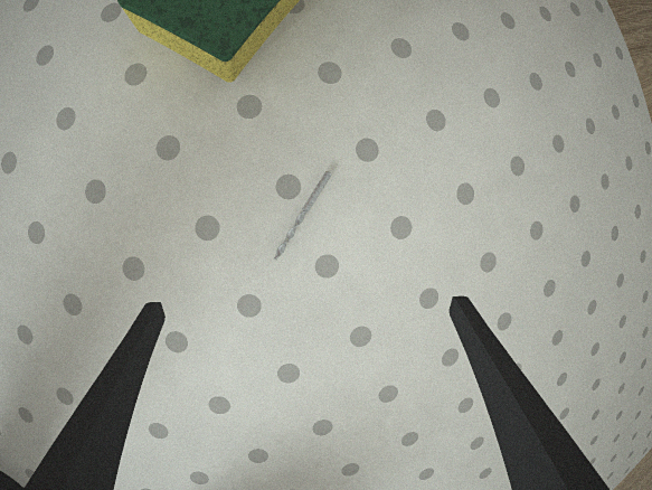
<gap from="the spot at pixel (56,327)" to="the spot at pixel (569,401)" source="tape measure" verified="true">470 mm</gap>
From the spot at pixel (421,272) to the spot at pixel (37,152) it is 270 mm.
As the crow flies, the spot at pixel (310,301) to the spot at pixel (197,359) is 84 mm.
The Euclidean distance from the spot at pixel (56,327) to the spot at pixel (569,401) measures 470 mm.
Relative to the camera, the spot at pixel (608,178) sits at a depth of 265 mm.
